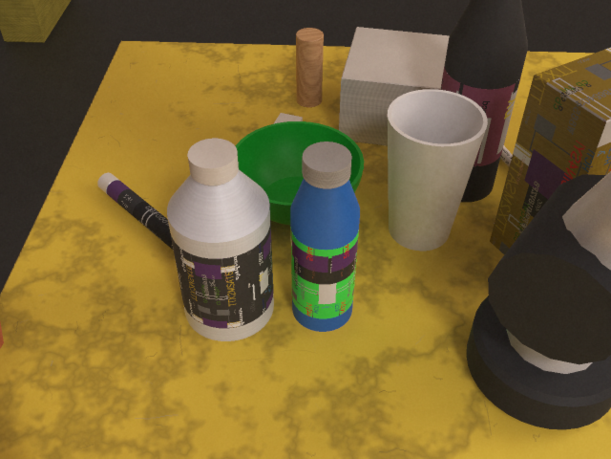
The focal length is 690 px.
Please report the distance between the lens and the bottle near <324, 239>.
The camera is 17.2 inches from the bottle near <324, 239>.
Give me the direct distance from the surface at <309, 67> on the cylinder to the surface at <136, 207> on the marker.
I'd say 8.9 inches.
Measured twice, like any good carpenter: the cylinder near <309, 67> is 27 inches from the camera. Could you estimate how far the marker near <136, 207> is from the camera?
That's 23 inches.
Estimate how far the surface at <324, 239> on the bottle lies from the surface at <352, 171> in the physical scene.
6.6 inches
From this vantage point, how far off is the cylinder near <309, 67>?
I'll go with the given 27 inches.
